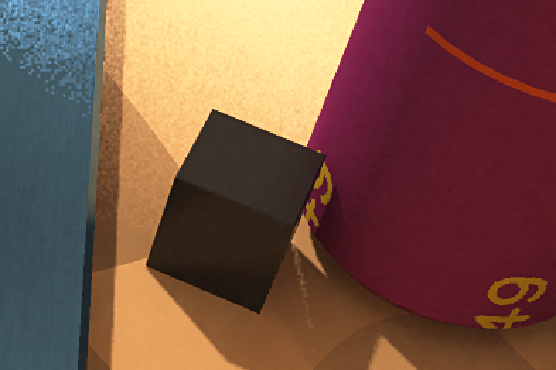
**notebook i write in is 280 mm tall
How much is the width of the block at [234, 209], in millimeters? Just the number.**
25

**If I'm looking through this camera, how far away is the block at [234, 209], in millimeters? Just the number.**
349

